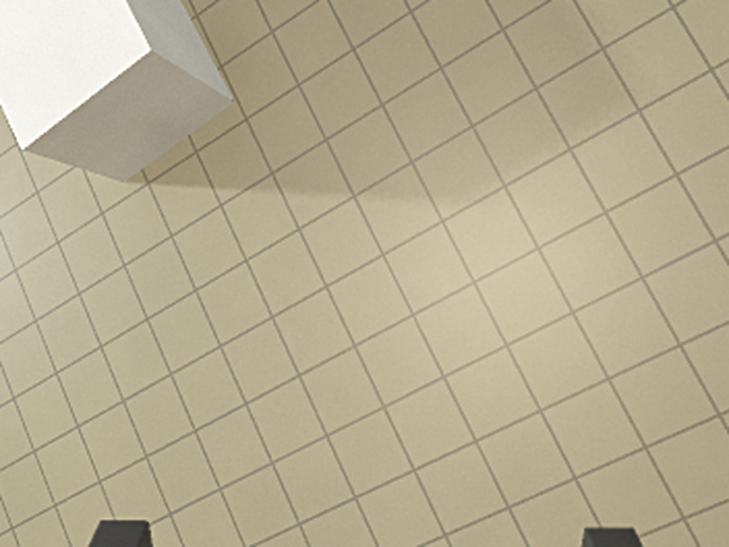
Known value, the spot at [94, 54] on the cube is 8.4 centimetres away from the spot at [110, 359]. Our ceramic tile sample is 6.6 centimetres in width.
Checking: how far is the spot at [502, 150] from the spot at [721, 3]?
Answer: 5.6 centimetres
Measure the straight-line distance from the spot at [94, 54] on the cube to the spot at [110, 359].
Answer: 8.4 centimetres
